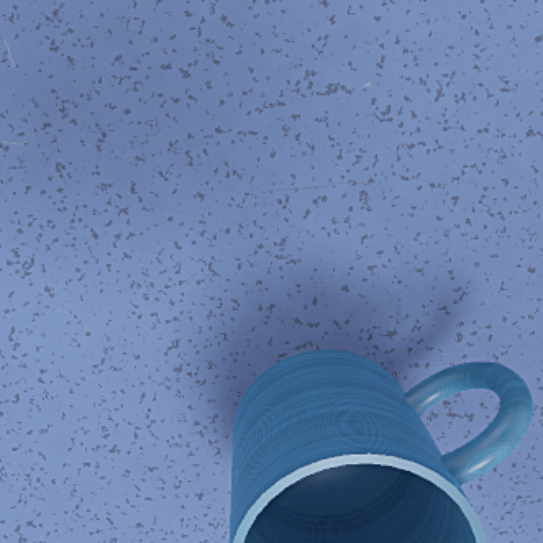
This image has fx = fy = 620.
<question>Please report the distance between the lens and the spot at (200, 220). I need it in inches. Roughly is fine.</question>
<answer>Roughly 9 inches</answer>
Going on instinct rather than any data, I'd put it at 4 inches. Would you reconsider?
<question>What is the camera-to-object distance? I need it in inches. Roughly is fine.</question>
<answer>Roughly 9 inches</answer>
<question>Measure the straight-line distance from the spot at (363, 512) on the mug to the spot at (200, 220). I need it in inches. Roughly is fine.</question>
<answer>Roughly 6 inches</answer>
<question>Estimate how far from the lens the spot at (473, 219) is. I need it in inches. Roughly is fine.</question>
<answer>Roughly 10 inches</answer>
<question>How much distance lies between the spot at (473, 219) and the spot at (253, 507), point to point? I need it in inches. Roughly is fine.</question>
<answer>Roughly 5 inches</answer>
